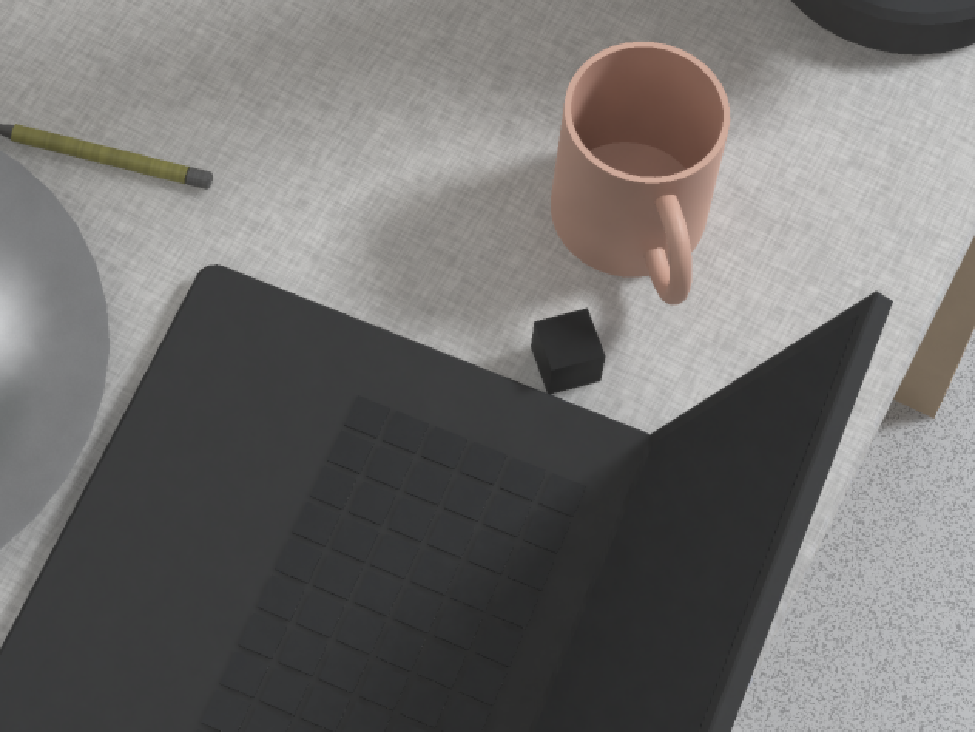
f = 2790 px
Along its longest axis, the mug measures 0.11 m.
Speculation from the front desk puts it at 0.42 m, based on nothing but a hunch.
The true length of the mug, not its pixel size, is 0.11 m.
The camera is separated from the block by 1.27 m.
